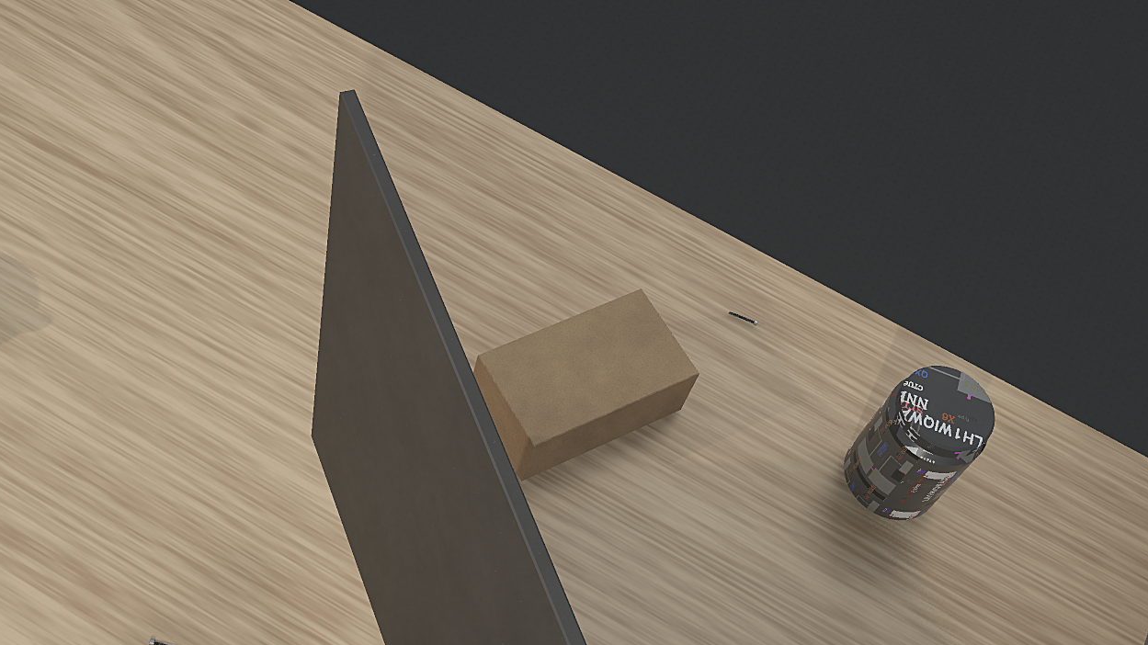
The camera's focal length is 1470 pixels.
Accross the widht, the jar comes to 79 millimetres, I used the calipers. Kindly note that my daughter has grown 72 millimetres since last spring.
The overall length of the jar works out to 138 millimetres.
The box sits 1162 millimetres from the camera.
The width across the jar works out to 79 millimetres.
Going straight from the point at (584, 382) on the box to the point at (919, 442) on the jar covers 260 millimetres.
